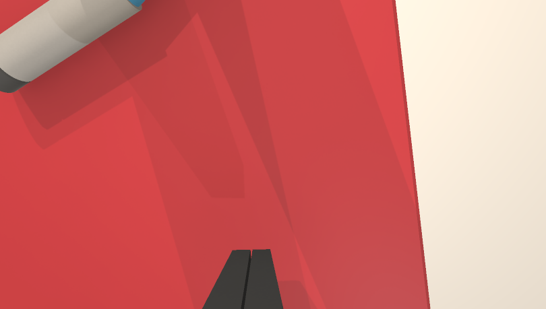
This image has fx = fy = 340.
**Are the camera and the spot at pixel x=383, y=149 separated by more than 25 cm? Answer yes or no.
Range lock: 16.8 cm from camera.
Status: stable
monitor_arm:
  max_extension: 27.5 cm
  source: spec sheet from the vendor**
no

